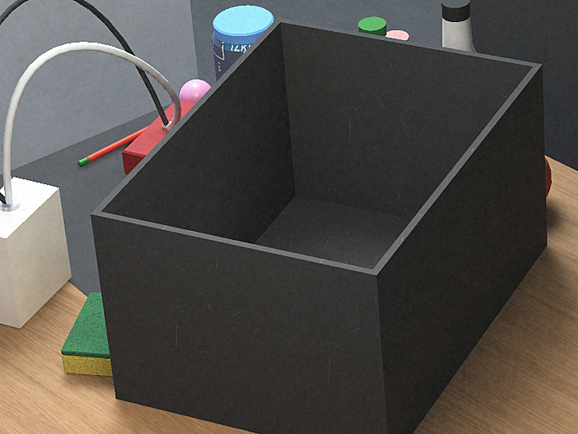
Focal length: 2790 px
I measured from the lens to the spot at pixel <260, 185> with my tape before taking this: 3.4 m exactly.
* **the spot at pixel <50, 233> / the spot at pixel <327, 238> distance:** 0.34 m
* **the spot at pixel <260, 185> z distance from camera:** 3.4 m
